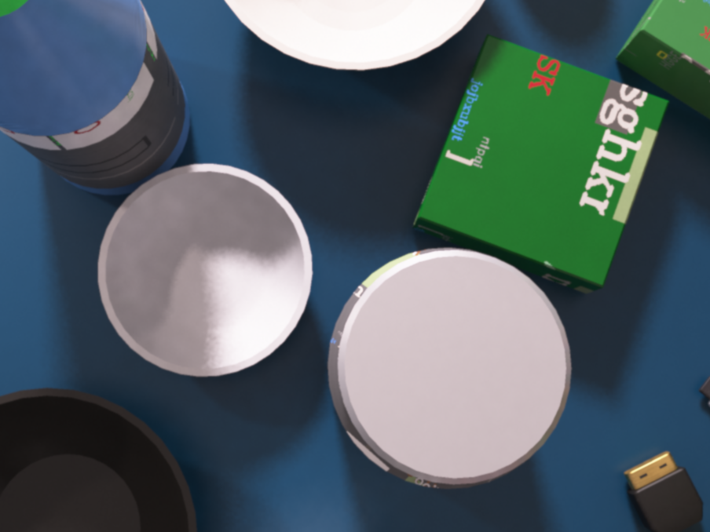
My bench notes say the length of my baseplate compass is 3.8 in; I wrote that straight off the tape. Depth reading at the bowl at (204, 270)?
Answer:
Along the camera's viewing axis, the bowl at (204, 270) is 17.3 in out.
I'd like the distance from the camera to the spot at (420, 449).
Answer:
The spot at (420, 449) sits 12.4 in from the camera.
